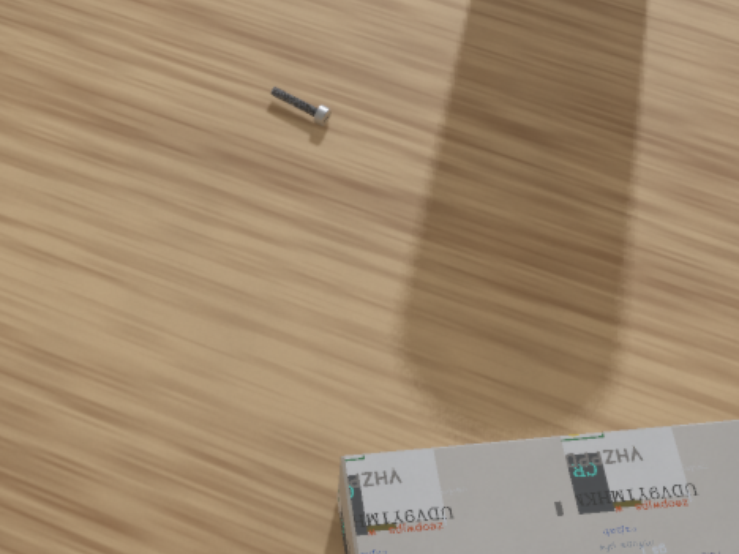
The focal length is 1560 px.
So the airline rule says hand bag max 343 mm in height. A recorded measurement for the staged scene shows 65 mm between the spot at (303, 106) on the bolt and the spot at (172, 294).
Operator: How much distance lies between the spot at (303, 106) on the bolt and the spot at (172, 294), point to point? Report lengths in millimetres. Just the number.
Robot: 65
